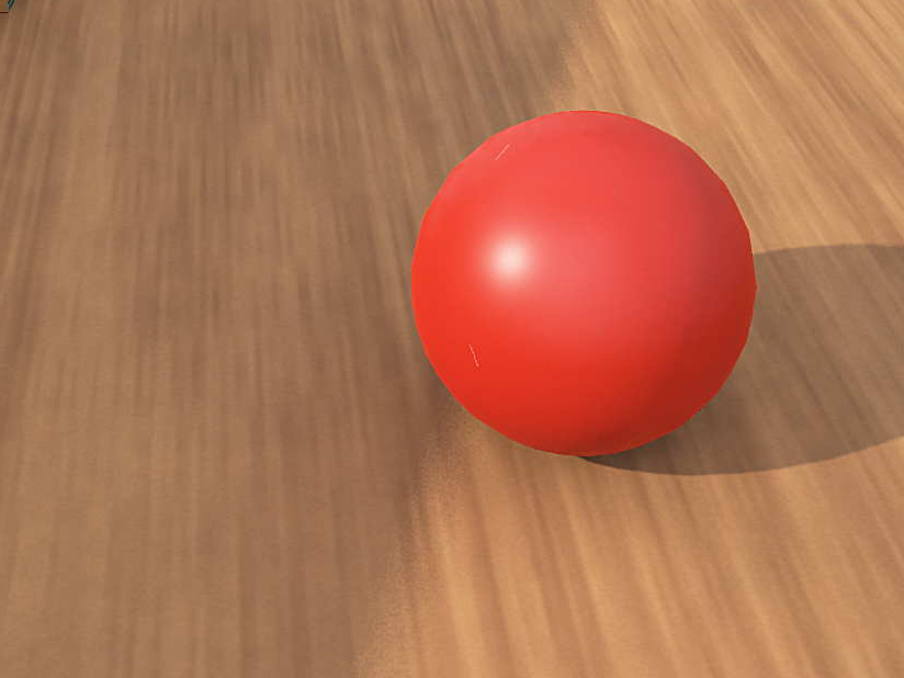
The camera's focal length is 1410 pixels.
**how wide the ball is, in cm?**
5.4

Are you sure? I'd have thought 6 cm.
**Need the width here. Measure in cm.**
5.4

